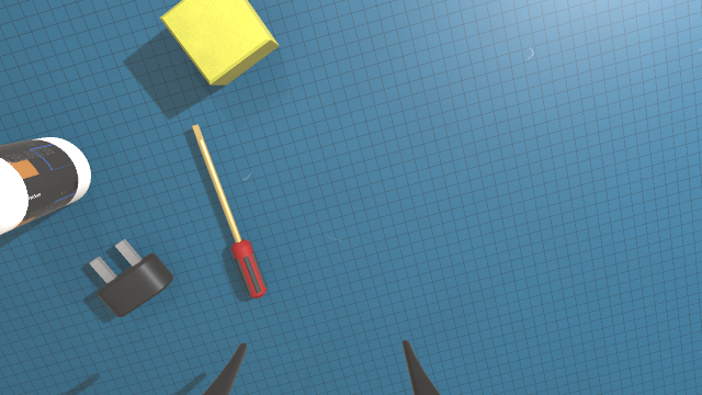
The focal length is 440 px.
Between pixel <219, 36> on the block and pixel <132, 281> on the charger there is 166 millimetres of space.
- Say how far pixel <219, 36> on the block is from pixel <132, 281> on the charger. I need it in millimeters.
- 166 millimeters
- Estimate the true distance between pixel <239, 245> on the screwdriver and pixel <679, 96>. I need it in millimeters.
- 311 millimeters
